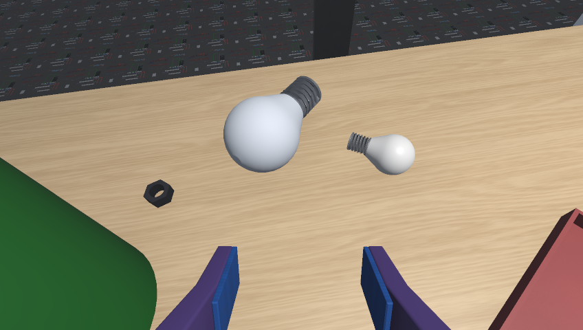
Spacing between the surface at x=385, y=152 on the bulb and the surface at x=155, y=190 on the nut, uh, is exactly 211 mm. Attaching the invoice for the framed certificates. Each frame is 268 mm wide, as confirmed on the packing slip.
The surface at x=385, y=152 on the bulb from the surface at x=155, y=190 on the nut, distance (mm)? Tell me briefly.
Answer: No need to estimate: it's 211 mm.
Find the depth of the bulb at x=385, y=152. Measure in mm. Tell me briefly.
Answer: That's 235 mm.
